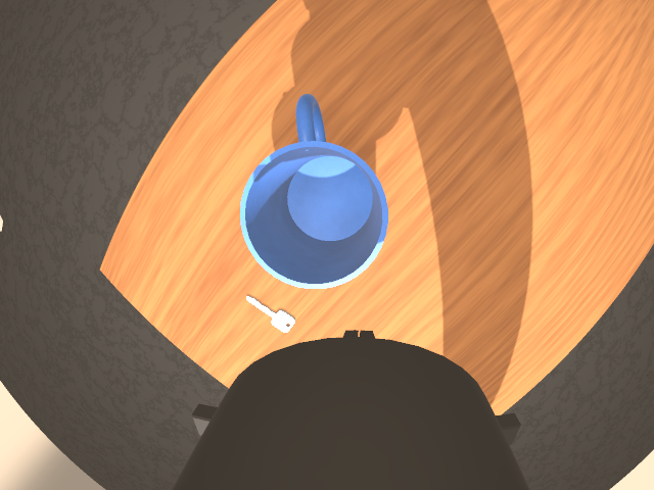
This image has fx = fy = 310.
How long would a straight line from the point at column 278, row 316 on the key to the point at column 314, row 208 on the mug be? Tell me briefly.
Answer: 111 mm or so.
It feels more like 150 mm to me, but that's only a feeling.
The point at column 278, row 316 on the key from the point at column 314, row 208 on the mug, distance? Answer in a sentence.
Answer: It comes to 111 mm.
